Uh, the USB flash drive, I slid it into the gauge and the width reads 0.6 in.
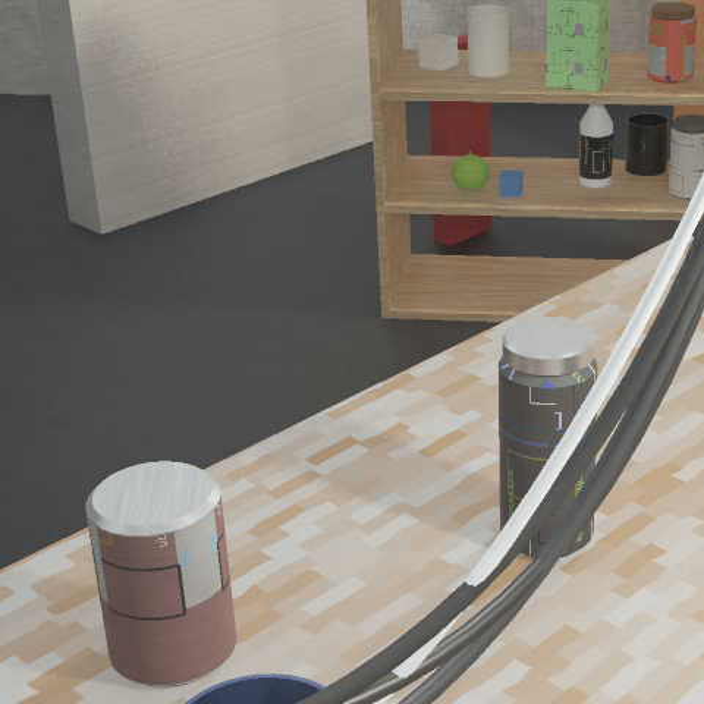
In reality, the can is 2.8 in wide.
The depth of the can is 31.8 in.
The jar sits 35.3 in from the camera.
